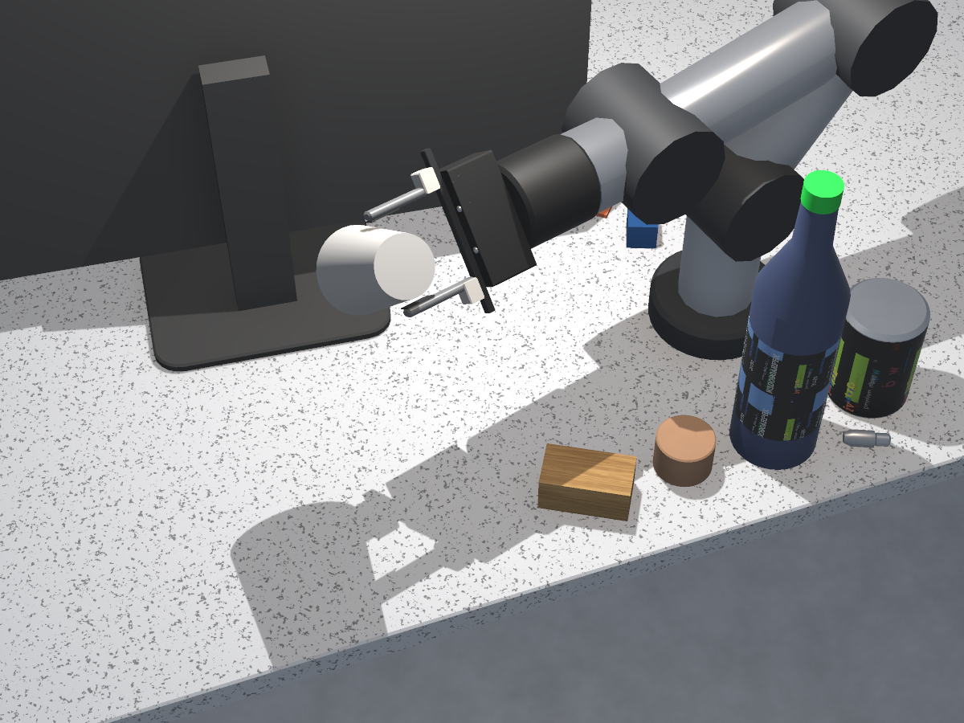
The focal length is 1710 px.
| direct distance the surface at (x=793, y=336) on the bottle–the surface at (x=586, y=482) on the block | 0.7 feet |
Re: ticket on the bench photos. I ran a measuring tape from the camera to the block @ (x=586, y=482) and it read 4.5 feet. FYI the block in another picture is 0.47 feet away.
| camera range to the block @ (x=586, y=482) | 4.5 feet |
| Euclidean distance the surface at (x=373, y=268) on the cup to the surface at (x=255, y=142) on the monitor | 0.8 feet |
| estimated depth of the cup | 3.9 feet |
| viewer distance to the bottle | 4.3 feet |
